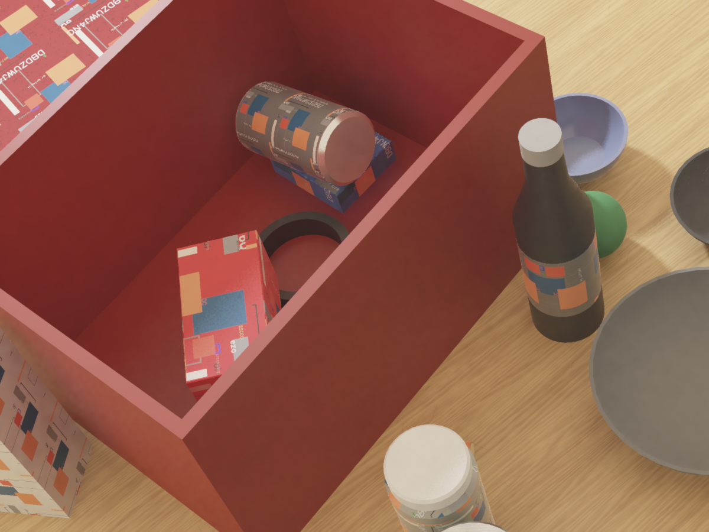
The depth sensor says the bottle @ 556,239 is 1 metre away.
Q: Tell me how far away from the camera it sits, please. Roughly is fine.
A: 1 metre.
